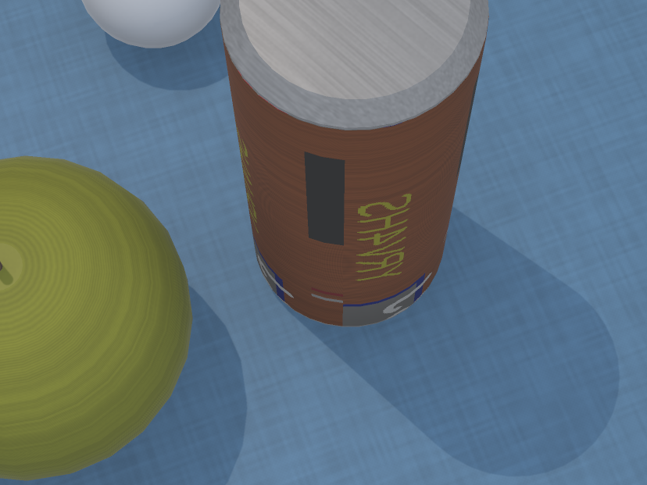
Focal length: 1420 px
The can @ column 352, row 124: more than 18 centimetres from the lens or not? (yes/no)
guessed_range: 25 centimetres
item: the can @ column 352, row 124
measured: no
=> Yes.
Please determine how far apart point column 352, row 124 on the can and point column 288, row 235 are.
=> 7 centimetres.
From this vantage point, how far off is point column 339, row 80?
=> 27 centimetres.
